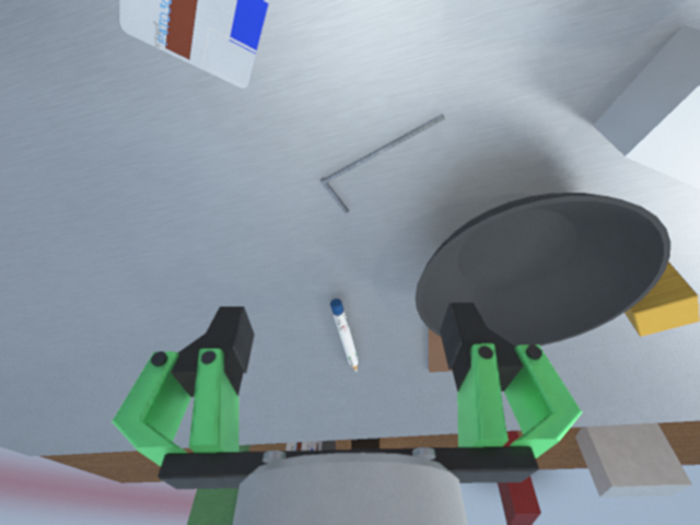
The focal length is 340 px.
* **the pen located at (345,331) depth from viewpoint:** 29.1 cm
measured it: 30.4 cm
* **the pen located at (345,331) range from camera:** 30.4 cm
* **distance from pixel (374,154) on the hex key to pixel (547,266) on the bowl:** 15.3 cm
